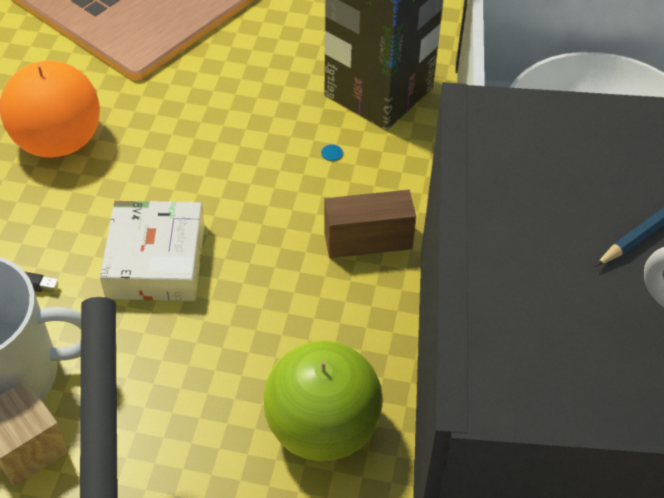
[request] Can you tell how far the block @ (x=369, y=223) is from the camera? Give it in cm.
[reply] 85.4 cm
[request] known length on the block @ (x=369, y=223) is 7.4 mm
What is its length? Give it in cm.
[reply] I think there's been a mix-up: it looks like 7.4 cm, not 7.4 mm.
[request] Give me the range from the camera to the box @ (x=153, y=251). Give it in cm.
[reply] 84.6 cm
